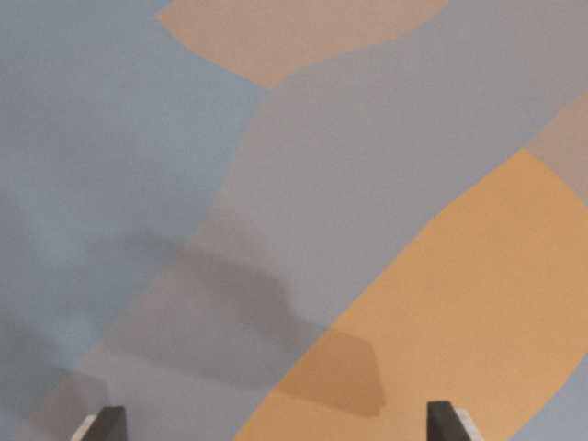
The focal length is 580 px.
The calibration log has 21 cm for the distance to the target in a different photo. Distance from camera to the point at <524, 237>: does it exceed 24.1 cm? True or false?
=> false
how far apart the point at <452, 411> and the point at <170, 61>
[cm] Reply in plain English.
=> Looks like 11.9 cm.
